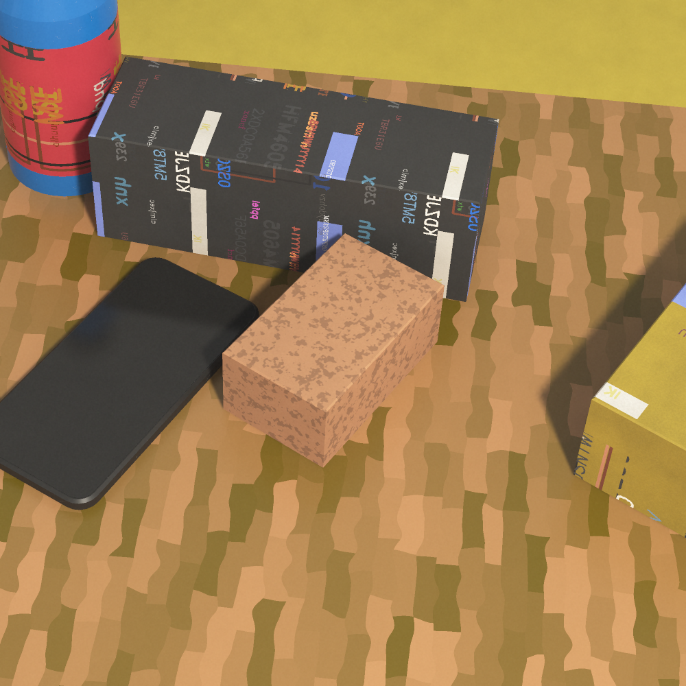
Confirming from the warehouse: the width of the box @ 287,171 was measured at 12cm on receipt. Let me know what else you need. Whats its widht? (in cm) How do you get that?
Real span = 12.0 cm, as given
So the width is 12.0 cm.
